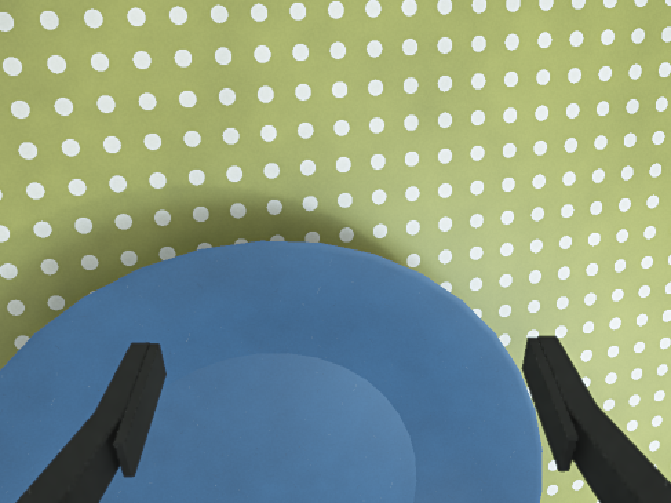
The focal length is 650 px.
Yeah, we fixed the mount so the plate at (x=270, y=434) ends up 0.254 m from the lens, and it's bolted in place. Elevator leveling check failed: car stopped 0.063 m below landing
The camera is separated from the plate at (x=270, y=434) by 0.254 m.
